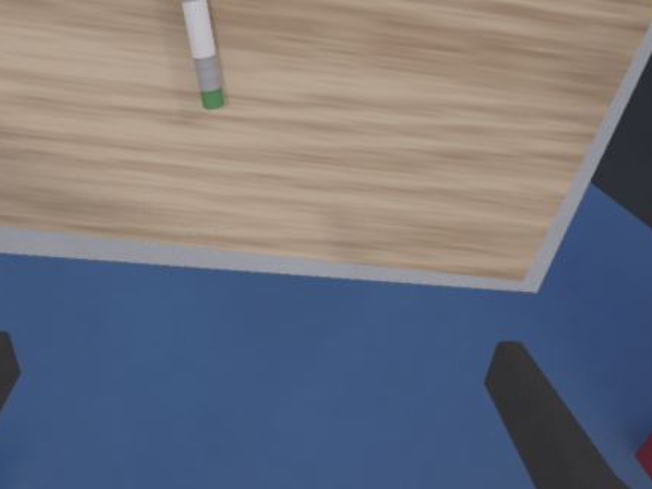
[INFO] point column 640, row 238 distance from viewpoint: 1378 millimetres
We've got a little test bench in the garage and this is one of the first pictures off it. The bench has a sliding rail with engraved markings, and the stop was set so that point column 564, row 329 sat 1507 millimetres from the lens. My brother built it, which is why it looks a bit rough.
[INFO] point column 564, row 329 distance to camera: 1507 millimetres
